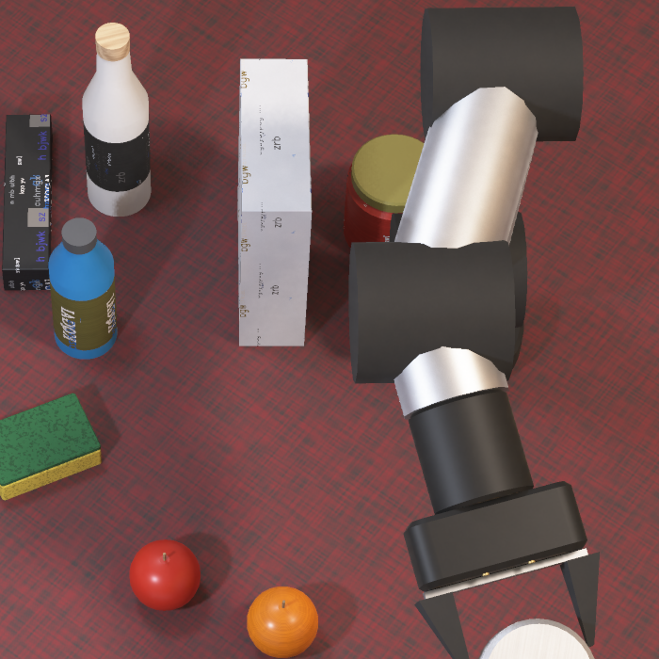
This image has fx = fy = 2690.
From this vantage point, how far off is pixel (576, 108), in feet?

6.6 feet

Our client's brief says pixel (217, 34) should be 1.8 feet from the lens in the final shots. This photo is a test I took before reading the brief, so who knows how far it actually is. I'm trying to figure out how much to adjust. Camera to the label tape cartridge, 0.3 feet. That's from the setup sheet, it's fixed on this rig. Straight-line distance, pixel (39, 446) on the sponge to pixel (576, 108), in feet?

2 feet

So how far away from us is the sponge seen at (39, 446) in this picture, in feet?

7.7 feet

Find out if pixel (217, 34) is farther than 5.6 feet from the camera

yep

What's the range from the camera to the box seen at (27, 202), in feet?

8.2 feet

